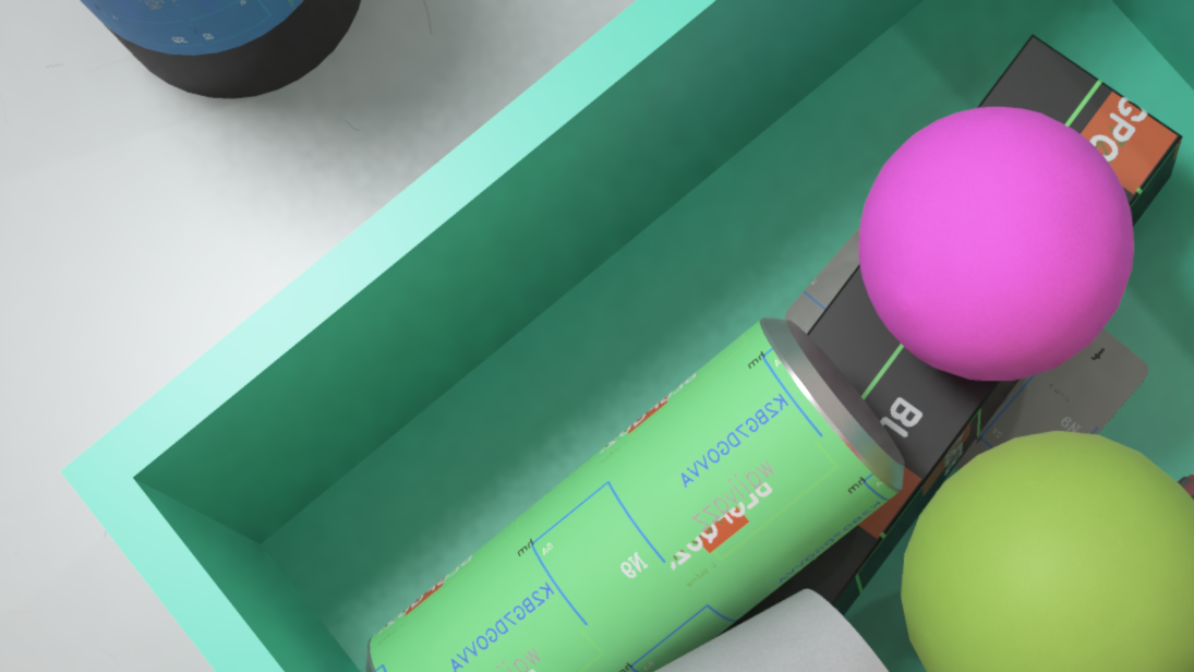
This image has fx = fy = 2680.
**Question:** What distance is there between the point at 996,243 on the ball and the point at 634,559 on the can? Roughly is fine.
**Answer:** 11cm.

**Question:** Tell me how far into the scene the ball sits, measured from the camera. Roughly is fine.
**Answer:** 62cm.

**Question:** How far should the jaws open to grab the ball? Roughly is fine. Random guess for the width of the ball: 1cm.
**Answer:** 7cm.

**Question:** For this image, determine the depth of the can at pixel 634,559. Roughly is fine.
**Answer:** 63cm.

